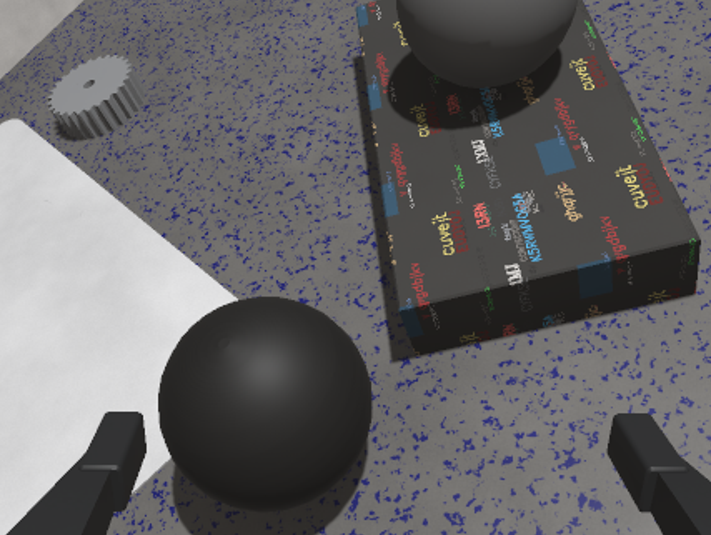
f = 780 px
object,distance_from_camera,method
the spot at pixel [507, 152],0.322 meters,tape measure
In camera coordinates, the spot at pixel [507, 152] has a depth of 0.322 meters.
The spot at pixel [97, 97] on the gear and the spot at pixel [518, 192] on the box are 0.282 meters apart.
